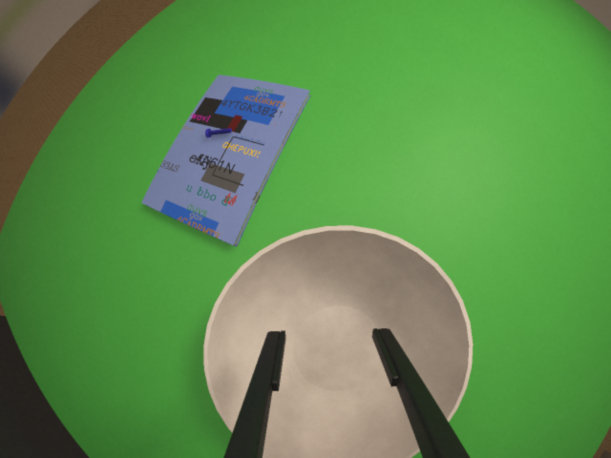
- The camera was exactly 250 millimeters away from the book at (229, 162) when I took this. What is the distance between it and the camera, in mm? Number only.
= 250
